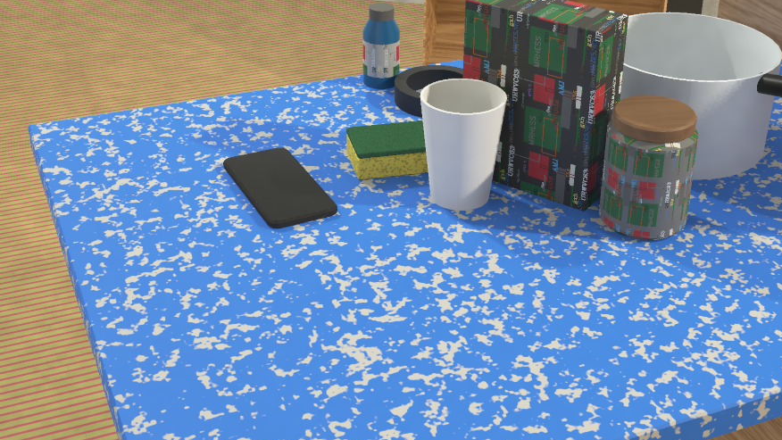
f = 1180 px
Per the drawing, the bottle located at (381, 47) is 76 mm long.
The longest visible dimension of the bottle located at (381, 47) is 76 mm.
